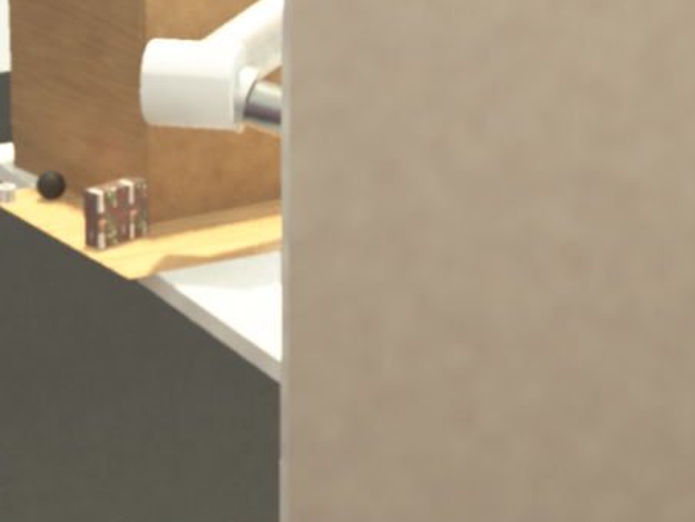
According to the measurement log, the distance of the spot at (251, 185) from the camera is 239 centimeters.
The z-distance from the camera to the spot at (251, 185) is 239 centimeters.
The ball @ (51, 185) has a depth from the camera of 239 centimeters.
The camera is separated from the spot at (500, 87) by 196 centimeters.
